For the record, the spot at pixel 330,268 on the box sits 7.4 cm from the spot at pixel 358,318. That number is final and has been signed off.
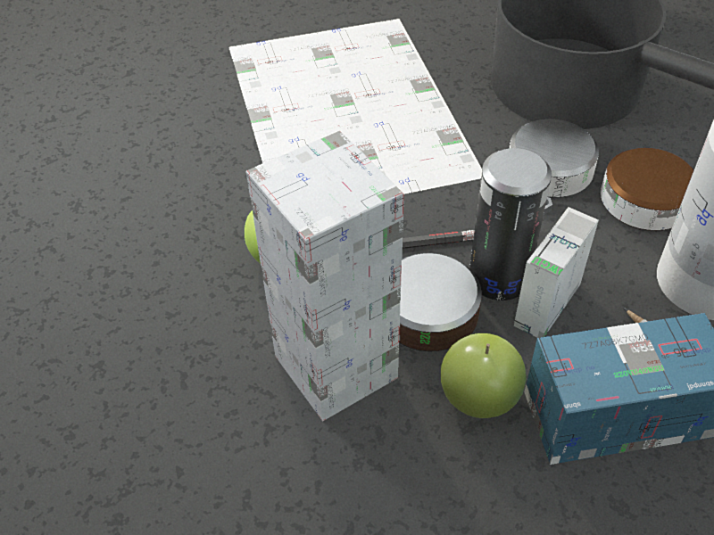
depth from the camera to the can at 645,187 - 82.5 cm
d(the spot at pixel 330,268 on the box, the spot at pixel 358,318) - 7.4 cm
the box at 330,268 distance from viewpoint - 56.7 cm
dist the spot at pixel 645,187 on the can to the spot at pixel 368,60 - 39.1 cm
